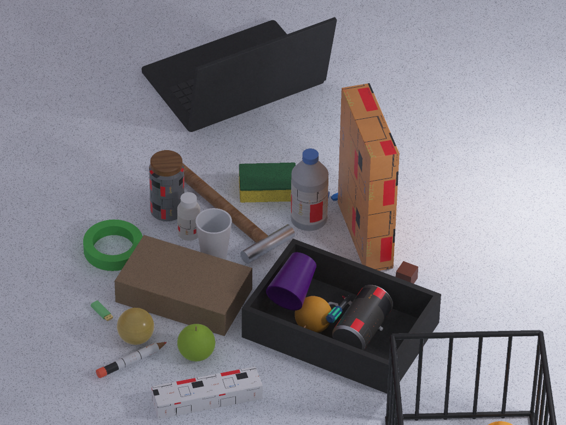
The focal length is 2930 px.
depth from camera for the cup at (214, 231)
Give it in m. roughly 5.42 metres
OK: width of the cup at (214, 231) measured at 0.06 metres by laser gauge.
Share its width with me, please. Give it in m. 0.06 metres
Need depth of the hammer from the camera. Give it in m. roughly 5.54 metres
